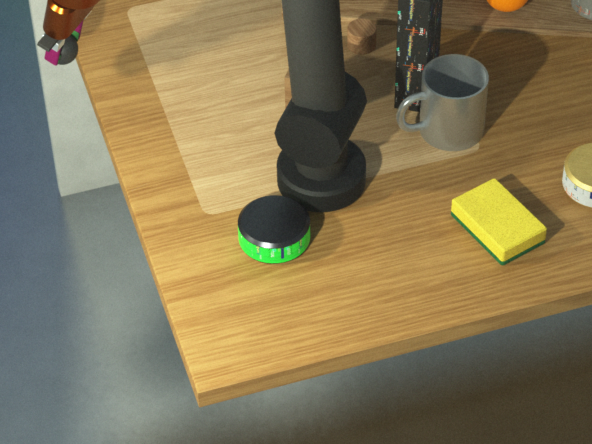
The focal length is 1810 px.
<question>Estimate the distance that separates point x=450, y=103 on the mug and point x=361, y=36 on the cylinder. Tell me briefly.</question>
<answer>Just about 0.21 m.</answer>
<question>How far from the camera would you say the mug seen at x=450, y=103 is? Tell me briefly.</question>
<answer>About 2.19 m from the camera.</answer>
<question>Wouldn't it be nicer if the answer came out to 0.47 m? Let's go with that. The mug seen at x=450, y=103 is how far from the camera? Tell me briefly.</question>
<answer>Close to 2.19 m.</answer>
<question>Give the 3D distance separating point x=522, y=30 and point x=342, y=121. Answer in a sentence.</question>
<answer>They're about 0.41 m apart.</answer>
